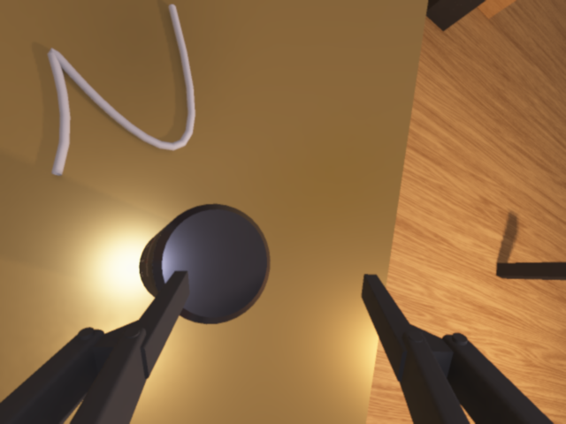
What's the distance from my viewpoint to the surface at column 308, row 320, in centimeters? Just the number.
32.5
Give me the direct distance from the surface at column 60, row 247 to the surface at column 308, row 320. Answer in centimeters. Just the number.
23.3
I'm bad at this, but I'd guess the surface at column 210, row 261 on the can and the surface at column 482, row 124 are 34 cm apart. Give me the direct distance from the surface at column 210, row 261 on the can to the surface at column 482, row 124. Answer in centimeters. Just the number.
250.3
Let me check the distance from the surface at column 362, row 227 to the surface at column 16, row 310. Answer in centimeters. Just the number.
33.4
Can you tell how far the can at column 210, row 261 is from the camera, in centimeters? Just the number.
16.6
